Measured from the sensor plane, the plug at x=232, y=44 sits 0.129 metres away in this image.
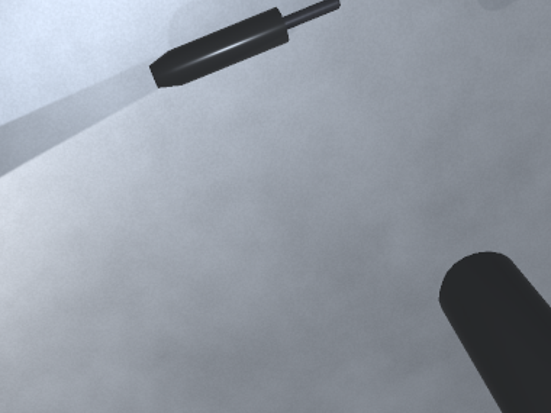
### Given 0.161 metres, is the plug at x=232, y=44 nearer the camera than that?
yes

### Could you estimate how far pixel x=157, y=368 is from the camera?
approximately 0.168 metres

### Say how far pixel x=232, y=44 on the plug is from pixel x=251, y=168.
approximately 0.034 metres

